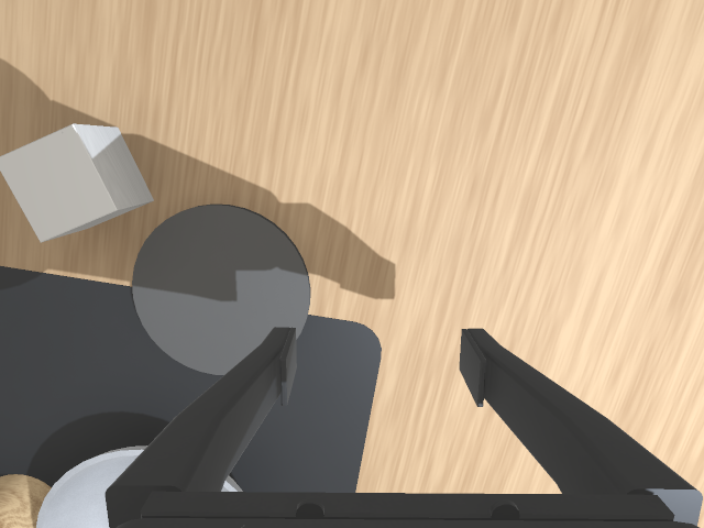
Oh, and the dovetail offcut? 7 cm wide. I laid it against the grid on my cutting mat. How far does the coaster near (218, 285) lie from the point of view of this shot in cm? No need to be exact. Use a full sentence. The camera is separated from the coaster near (218, 285) by 23 cm.
